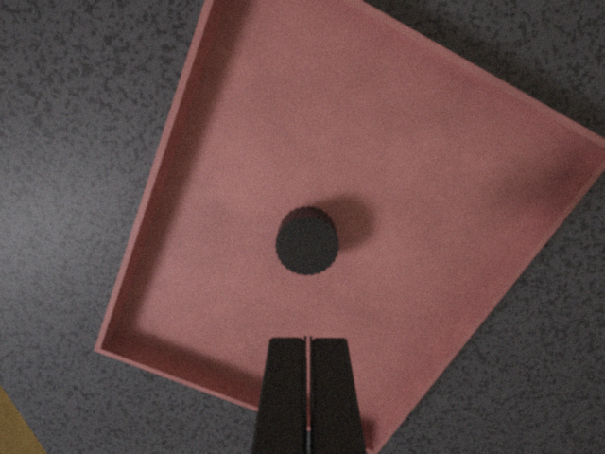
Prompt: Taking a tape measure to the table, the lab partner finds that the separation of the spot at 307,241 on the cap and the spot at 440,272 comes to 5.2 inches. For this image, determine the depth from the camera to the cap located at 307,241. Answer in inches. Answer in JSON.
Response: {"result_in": 10.2}

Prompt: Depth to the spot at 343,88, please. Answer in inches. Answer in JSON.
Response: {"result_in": 9.8}

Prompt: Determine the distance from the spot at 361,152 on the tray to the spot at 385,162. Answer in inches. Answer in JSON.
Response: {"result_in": 0.8}

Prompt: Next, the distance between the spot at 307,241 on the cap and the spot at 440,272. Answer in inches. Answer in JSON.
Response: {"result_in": 5.2}

